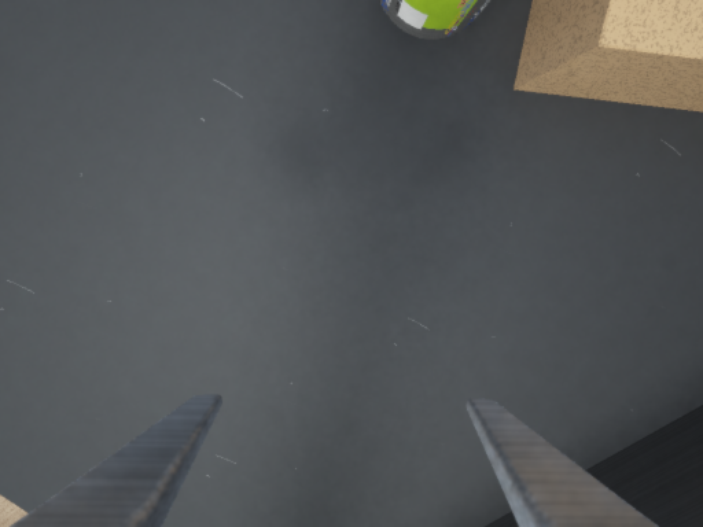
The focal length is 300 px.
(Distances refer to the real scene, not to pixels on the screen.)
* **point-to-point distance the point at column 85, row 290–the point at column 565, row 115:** 37 centimeters
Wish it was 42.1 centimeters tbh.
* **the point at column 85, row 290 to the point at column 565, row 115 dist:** 37 centimeters
